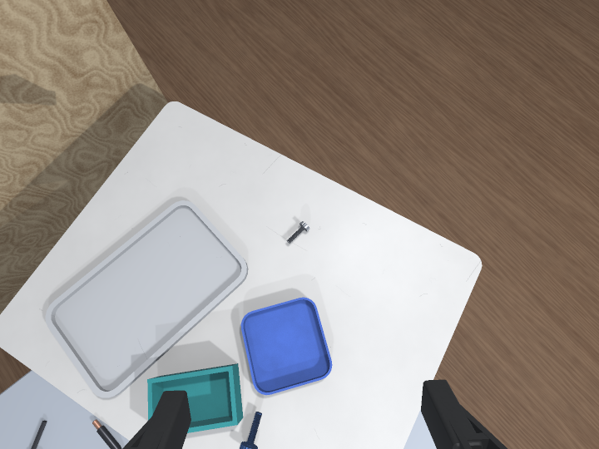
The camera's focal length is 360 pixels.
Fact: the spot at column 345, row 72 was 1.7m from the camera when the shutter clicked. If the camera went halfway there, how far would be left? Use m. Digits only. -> 0.85
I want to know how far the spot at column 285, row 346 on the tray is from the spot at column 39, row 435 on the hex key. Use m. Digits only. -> 0.389
